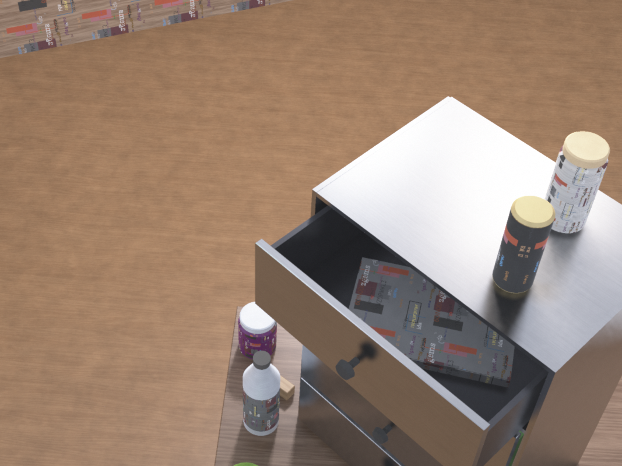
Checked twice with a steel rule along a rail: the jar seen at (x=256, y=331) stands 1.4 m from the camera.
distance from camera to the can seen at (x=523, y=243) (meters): 0.9
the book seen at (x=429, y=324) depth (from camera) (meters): 1.1
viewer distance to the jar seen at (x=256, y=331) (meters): 1.4
